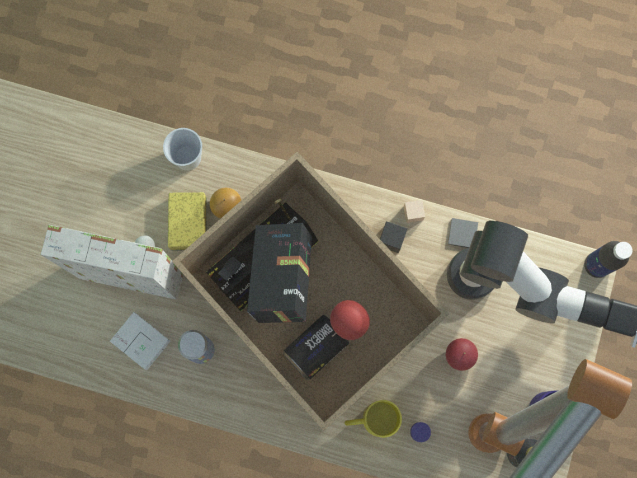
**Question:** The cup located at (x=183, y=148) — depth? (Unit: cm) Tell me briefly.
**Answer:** The cup located at (x=183, y=148) sits about 195 centimetres away.

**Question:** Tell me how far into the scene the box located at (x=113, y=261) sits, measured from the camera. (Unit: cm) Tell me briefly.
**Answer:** It's 163 centimetres away.

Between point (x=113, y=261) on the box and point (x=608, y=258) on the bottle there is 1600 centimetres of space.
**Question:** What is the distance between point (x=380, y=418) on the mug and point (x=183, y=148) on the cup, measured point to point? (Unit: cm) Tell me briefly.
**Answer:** approx 65 centimetres

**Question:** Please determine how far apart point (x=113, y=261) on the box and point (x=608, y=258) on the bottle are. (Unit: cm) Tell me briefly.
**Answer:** 1600 centimetres can't be right. It looks like about 88 centimetres.

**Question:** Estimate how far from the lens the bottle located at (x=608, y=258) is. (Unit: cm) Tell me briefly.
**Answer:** It's 178 centimetres away.

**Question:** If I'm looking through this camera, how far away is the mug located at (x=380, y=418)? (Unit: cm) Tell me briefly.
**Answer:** 185 centimetres or so.

